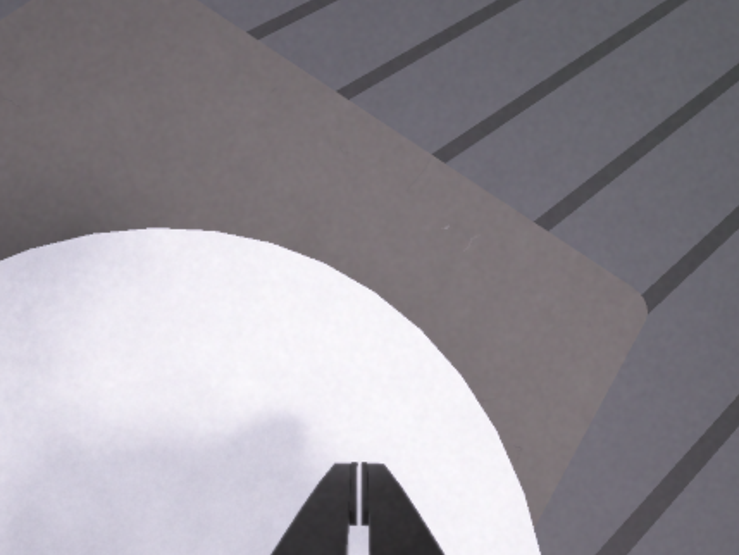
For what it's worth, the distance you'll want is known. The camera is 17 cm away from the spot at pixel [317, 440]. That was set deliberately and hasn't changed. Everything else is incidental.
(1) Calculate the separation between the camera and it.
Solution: 17 cm
